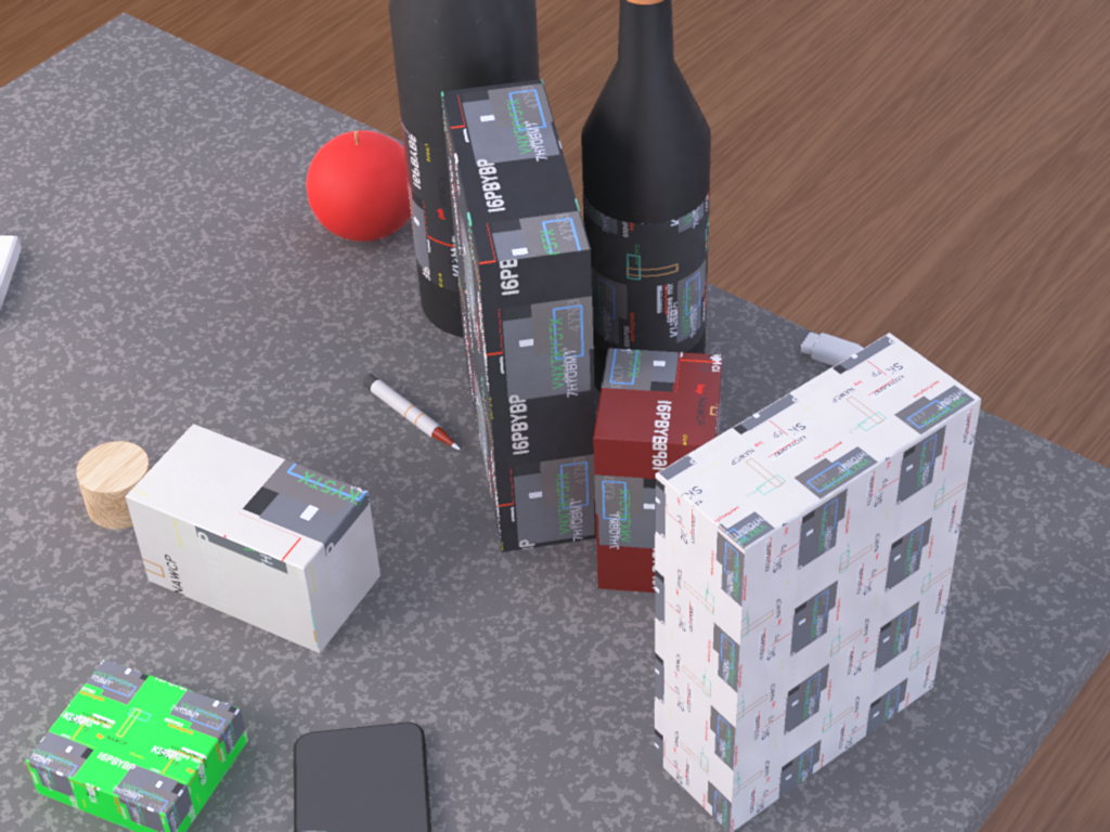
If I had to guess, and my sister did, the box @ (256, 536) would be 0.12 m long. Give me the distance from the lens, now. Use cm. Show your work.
True size ~ 14.6 cm
Edges: (137, 484), (372, 584)
Size in pixels = sqrt((372 - 137)**2 + (584 - 484)**2) = 255 px
Focal length ~ 1930 px
Depth = focal length * true size / size in pixels = 1930 * 14.6 / 255 = 110.5 cm
